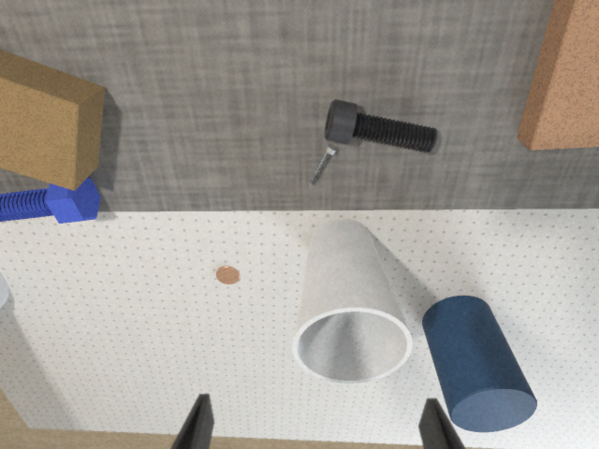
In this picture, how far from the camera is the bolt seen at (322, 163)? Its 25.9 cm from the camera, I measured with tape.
25.9 cm
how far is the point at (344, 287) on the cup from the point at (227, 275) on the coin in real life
13.8 cm
